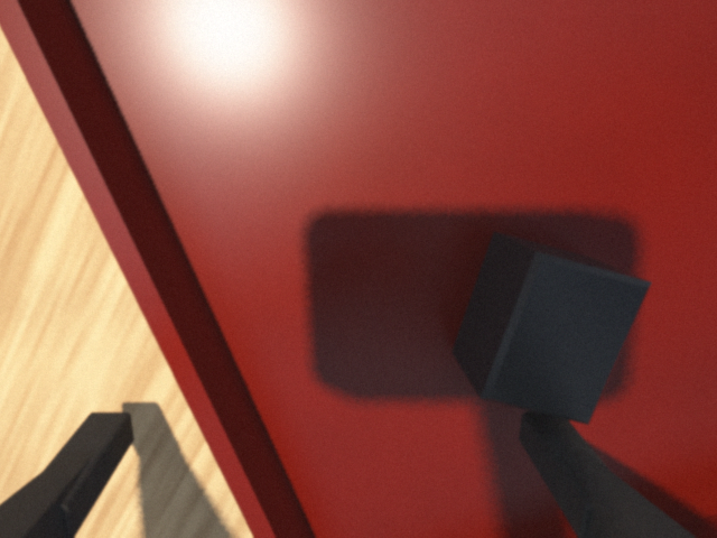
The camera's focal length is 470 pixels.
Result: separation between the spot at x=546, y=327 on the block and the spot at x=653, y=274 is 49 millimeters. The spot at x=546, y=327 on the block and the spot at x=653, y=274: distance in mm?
49 millimeters.
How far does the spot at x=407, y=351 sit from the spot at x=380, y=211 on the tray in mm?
Around 39 millimeters.
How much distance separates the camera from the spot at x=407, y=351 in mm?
Around 131 millimeters.
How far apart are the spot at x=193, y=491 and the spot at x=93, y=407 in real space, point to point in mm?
Around 39 millimeters.
